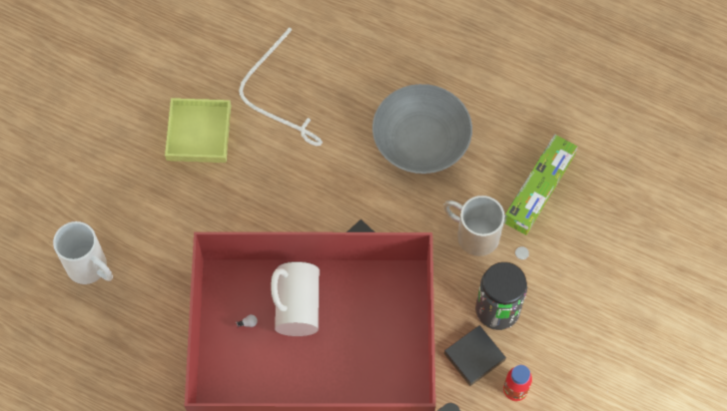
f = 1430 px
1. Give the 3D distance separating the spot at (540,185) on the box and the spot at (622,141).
Estimated: 0.2 metres.
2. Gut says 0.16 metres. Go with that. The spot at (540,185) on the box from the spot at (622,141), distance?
approx 0.2 metres
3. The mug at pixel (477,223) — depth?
2.53 metres.
